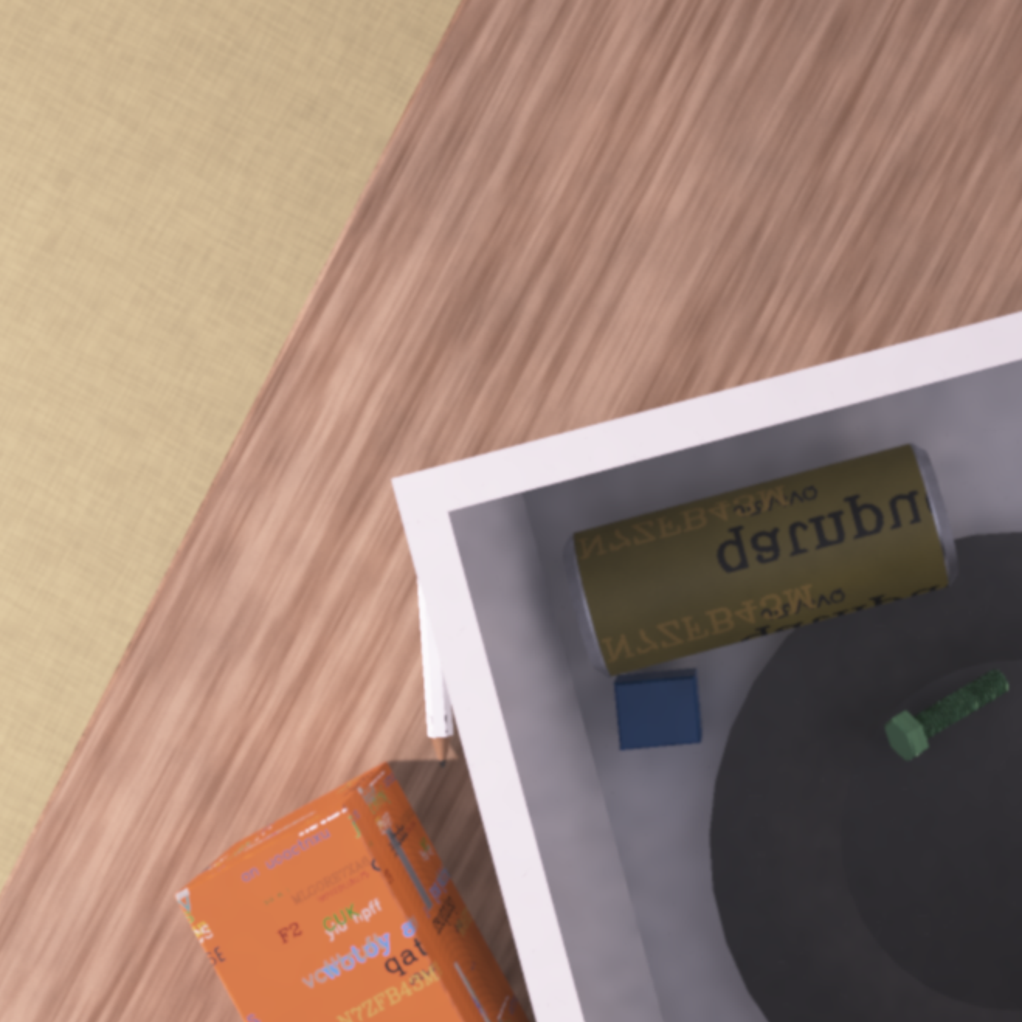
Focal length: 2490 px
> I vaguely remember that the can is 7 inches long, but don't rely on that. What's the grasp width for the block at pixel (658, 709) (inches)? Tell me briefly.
Just about 1.2 inches.
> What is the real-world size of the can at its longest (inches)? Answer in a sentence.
I'd put the can at 5.3 inches.
